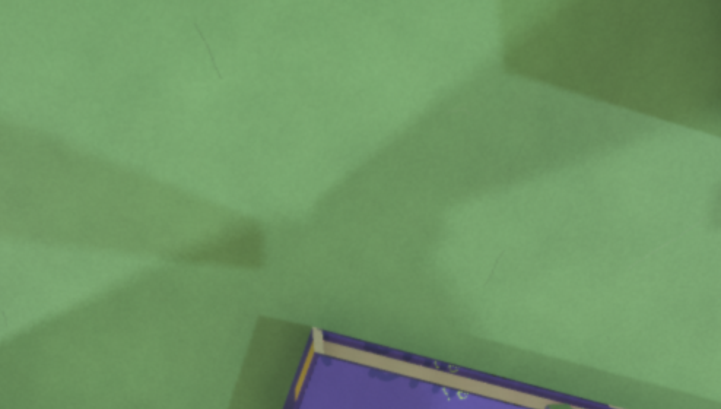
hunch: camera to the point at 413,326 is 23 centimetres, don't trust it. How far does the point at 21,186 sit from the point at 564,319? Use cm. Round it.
11 centimetres
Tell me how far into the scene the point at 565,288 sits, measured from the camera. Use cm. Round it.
17 centimetres
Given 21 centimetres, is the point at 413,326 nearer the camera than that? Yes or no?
yes
